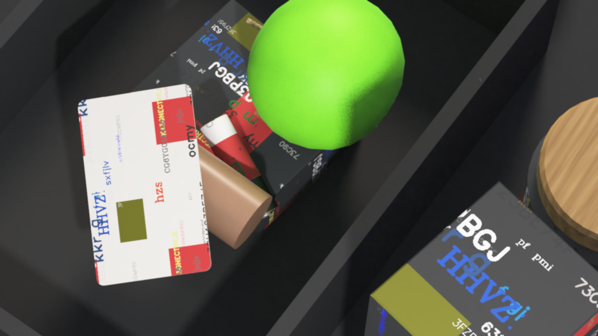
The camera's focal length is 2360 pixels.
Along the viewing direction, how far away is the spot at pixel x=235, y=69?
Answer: 114.2 cm.
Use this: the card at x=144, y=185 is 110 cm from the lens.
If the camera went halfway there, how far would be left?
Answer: 55 cm.
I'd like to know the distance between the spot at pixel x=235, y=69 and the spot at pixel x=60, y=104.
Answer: 9.3 cm.
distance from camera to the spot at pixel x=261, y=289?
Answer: 115.4 cm.
